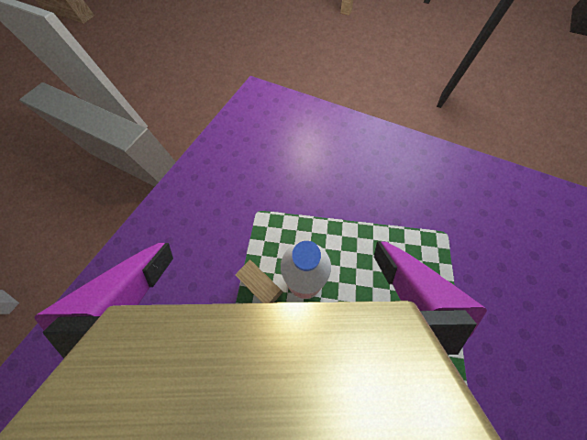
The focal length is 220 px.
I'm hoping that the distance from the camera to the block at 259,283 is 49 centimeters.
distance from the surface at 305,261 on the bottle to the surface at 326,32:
232.6 centimeters
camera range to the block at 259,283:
37.3 centimeters
